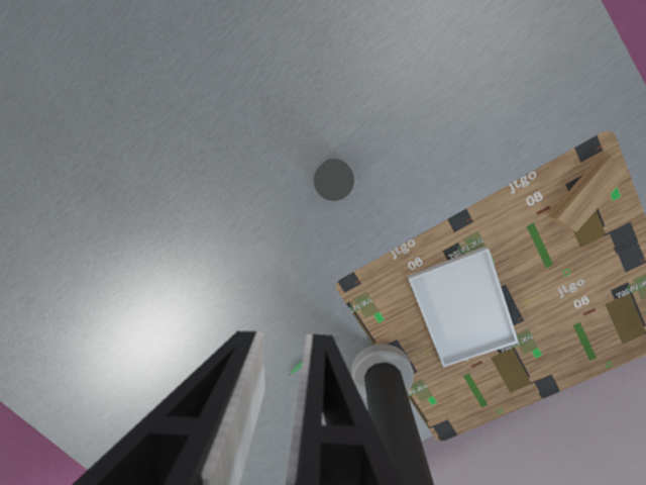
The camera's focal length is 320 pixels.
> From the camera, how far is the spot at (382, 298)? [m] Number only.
0.454
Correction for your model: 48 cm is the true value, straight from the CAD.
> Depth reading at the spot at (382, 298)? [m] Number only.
0.48
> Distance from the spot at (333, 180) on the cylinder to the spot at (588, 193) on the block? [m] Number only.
0.33
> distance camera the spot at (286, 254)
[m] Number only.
0.467
